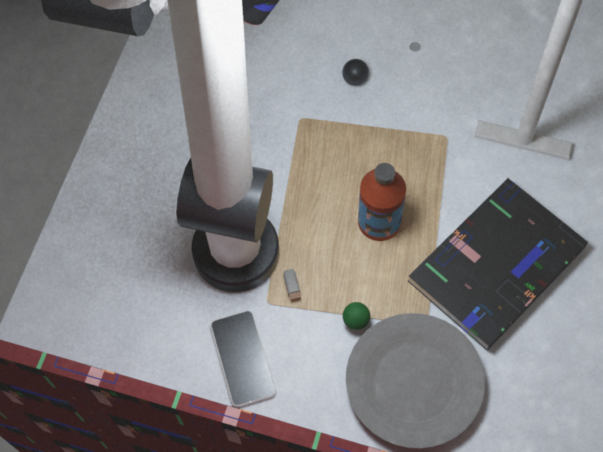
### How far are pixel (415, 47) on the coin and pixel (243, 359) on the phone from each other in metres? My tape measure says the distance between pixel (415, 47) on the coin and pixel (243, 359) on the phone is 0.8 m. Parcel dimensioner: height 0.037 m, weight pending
0.8

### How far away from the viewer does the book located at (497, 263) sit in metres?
2

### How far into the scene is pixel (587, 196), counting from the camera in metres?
2.1

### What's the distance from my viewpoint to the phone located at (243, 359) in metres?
1.9

